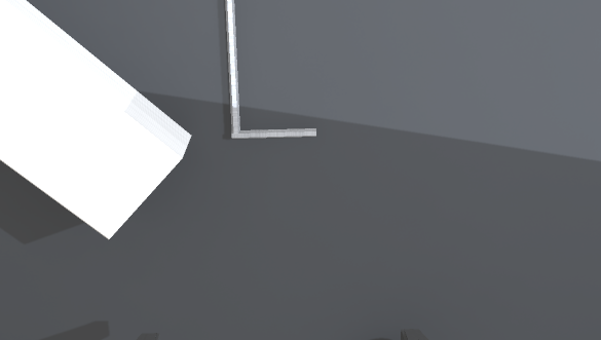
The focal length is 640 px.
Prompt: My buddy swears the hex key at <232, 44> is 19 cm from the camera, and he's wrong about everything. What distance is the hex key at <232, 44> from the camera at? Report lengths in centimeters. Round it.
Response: 21 cm.

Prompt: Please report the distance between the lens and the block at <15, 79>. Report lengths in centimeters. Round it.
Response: 19 cm.

